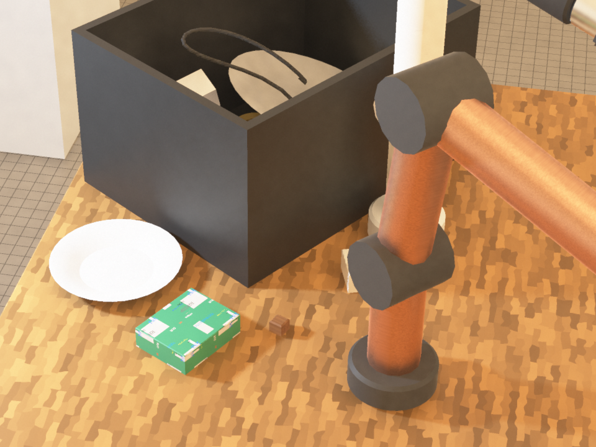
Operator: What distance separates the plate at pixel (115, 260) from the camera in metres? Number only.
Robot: 1.73
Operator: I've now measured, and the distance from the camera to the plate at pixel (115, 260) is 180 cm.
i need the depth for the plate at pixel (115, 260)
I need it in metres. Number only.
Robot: 1.8
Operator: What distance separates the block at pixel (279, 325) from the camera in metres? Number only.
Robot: 1.69
